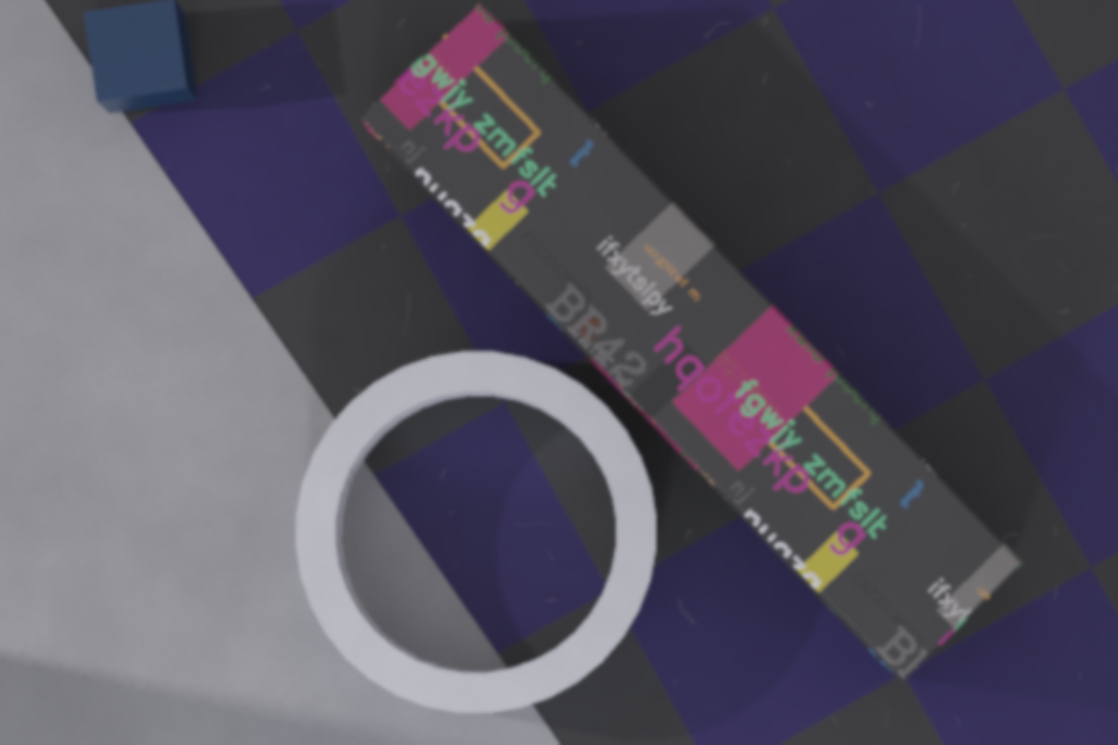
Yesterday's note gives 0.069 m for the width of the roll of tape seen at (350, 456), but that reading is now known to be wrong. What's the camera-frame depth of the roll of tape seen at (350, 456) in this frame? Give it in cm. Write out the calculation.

True size ~ 9.6 cm
Opposite edges: (296, 533), (654, 533)
Size in the image = 654 - 296 = 358 px
Focal length ~ 3710 px
Distance = focal length * true size / size in the image = 3710 * 9.6 / 358 = 99.5 cm
